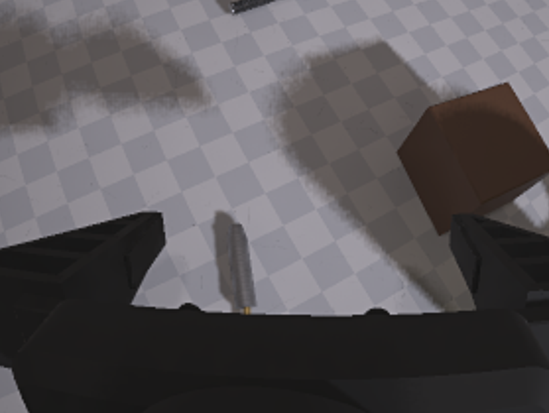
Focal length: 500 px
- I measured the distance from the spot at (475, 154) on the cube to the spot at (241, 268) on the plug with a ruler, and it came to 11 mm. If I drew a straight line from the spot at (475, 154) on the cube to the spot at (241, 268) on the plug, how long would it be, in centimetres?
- That 11 mm doesn't fit this picture. I'd estimate 11.3 centimetres.
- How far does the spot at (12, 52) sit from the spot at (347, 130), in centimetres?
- approx. 19.7 centimetres
